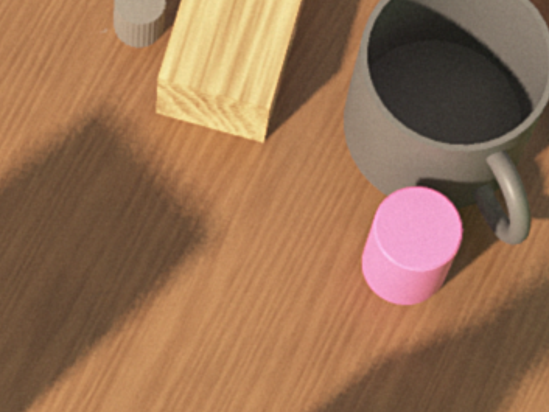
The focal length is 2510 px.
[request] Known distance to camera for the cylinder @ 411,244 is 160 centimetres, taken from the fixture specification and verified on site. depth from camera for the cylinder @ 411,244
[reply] 160 centimetres
